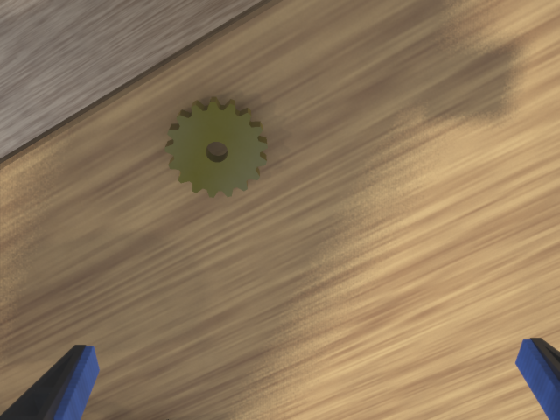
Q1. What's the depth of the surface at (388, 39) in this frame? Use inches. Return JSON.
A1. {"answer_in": 7.8}

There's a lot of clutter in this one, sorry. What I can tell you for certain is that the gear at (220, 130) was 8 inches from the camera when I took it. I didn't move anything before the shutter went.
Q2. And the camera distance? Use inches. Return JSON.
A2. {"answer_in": 8}

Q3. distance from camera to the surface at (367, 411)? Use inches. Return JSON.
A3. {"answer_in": 11.9}

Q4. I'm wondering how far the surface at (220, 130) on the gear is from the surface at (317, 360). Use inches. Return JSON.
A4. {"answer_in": 5.9}

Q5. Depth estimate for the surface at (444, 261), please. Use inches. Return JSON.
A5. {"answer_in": 9.9}

